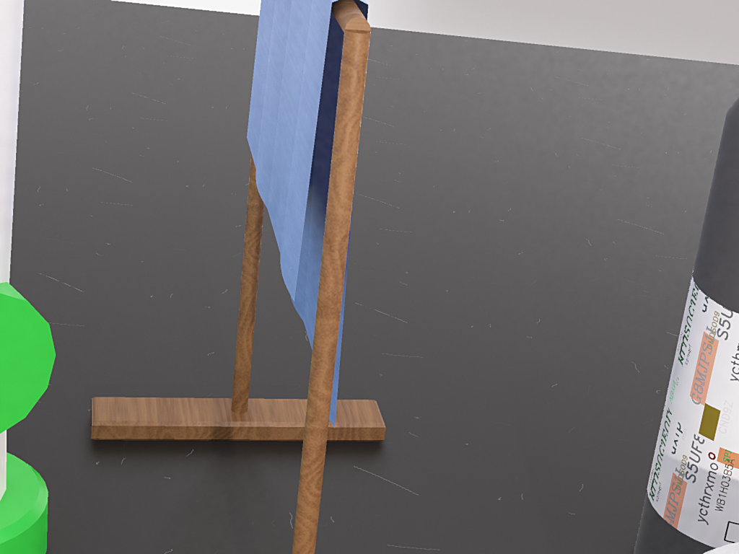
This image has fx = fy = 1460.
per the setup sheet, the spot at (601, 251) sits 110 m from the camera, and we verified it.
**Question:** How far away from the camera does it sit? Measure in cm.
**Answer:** It looks closer to 111.5 centimeters, so I'd double-check that 110 m.

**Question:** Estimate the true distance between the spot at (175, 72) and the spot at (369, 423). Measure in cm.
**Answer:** 71.4 centimeters

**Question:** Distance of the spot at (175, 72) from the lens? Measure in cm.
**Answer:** 143.6 centimeters

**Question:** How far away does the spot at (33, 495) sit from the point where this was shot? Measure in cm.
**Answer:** 66.6 centimeters

